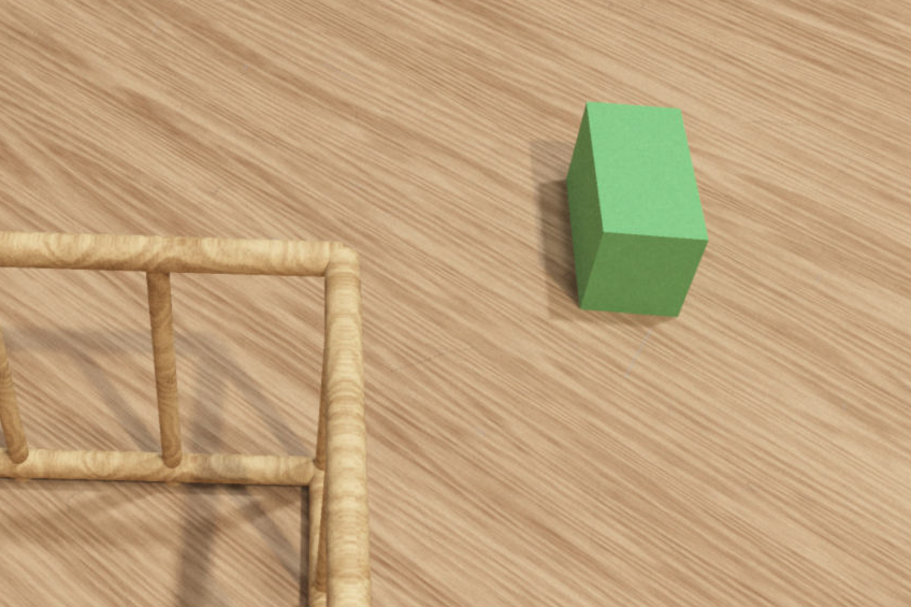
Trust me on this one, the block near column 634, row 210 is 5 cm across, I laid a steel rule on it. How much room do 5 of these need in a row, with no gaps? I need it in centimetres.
That would be 25 cm.
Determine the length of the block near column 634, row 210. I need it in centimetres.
8.2 cm.
